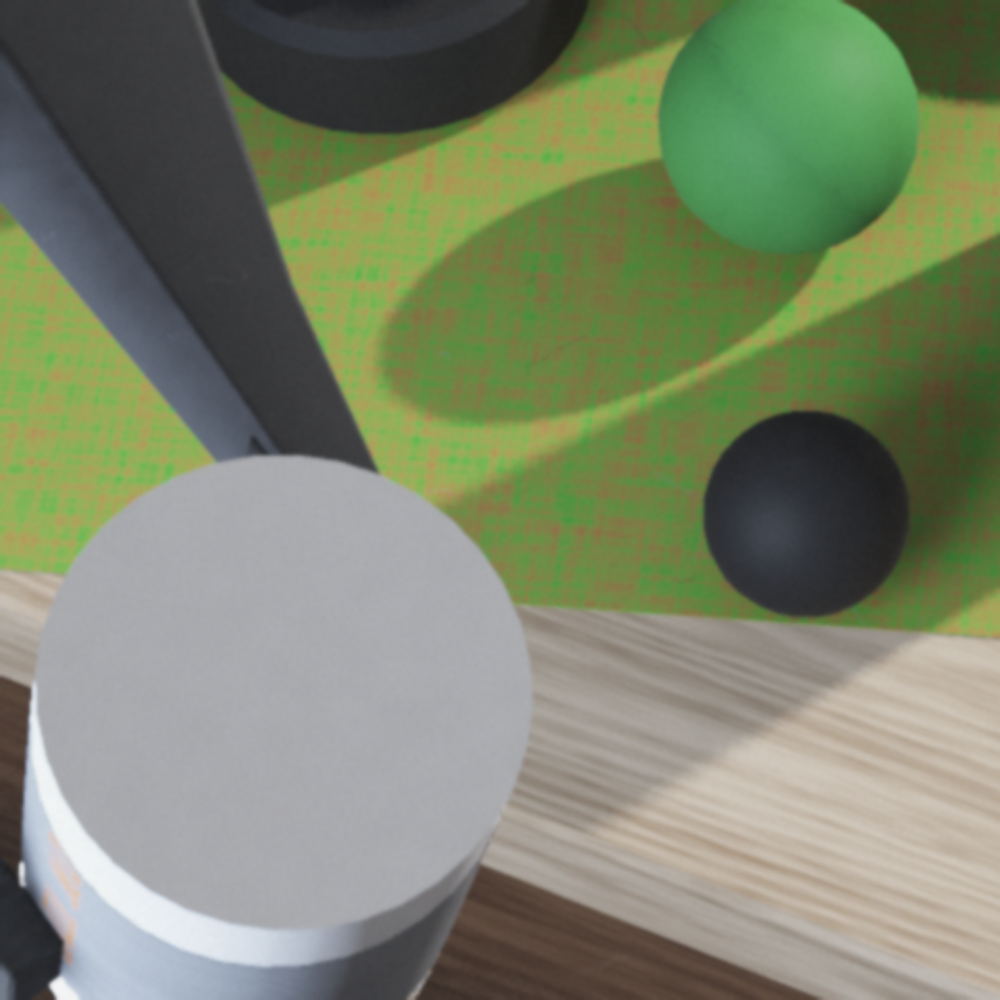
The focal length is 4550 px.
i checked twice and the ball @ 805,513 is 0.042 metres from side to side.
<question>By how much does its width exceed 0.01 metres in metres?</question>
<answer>0.032 metres</answer>
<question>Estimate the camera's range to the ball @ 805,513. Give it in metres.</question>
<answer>~0.925 metres</answer>
